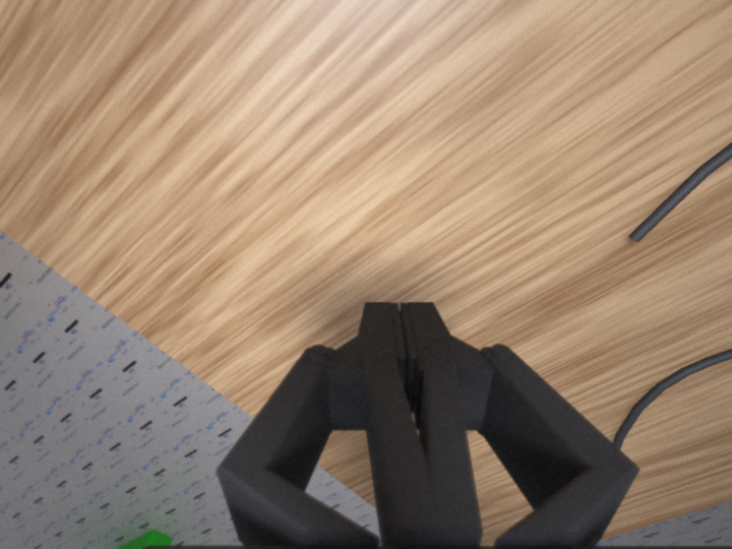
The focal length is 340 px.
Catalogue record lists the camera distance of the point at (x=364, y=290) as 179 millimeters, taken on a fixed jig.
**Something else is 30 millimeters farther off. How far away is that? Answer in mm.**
209

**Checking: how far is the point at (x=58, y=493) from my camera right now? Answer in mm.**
1753

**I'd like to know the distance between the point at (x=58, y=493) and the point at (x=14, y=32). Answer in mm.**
2519

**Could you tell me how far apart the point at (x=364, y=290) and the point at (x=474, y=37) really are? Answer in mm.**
119

